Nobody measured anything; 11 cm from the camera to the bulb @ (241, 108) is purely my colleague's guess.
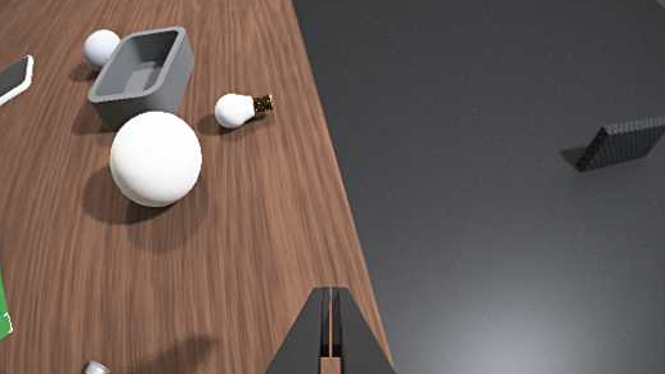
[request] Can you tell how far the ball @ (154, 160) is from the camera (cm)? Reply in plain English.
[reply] The depth is 18.6 cm.
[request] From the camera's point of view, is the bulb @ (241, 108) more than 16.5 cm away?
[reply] yes
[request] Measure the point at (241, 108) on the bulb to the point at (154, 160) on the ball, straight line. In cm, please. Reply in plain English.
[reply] That's roughly 8 cm.
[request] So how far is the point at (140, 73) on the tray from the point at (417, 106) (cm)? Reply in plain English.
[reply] That's roughly 145.7 cm.
